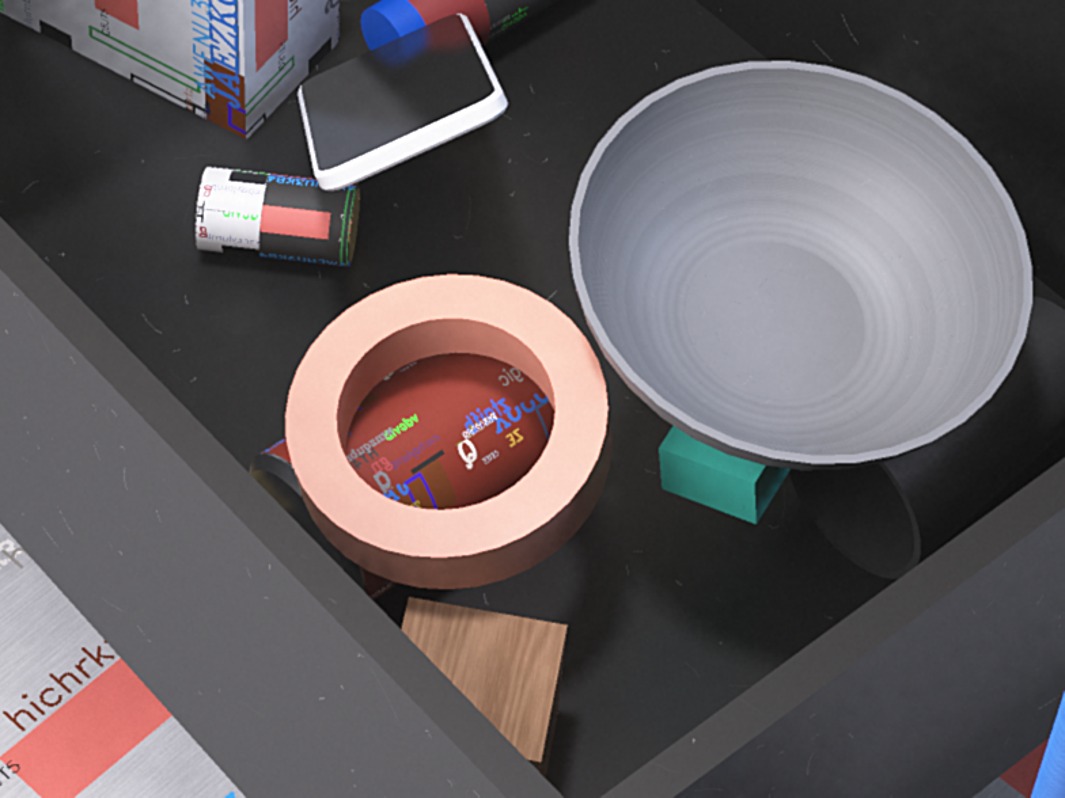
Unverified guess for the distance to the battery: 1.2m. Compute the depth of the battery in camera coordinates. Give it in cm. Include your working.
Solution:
True size ~ 6.3 cm
Endpoints: (197, 207), (356, 225)
Apparent size = sqrt((356 - 197)**2 + (225 - 207)**2) = 160 px
Focal length ~ 3260 px
Distance from the camera = focal length * true size / apparent size = 3260 * 6.3 / 160 = 128.4 cm
